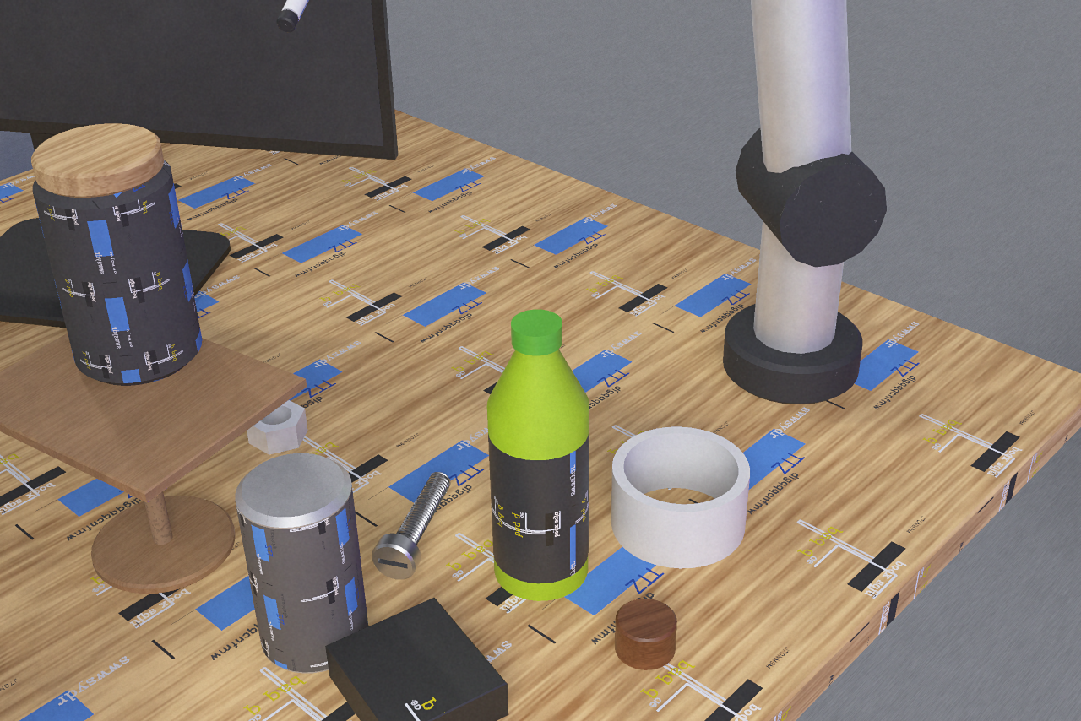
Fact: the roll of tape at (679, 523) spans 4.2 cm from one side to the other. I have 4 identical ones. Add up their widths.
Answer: 16.8 cm
